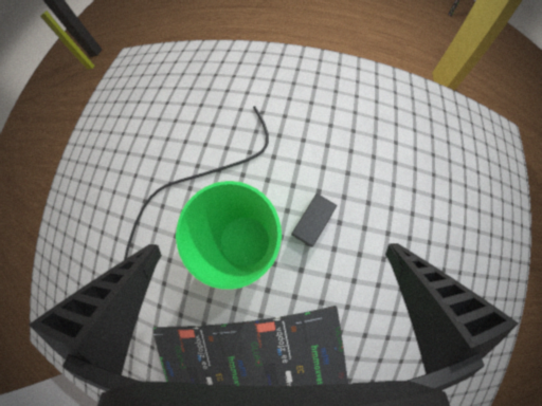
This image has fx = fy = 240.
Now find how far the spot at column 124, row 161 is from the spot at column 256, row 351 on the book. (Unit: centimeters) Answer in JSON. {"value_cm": 33.1}
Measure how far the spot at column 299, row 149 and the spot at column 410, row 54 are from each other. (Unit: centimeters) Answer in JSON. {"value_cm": 198.2}
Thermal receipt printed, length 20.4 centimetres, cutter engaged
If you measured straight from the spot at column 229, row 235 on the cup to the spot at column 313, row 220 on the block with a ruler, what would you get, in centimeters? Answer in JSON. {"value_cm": 10.1}
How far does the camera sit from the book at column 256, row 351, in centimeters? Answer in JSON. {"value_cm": 23.5}
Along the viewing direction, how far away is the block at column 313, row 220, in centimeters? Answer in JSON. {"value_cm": 26.1}
